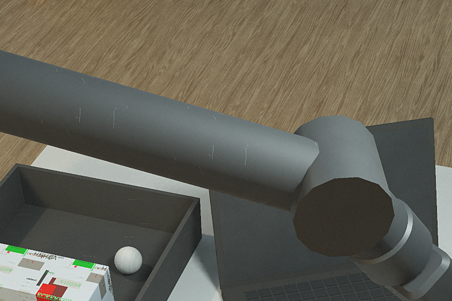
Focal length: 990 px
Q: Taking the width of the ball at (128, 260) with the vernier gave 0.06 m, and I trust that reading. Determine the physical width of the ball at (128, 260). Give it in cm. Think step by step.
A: Physical size = 6.0 cm (from the question)
No estimate is needed, so the answer is 6.0 cm.
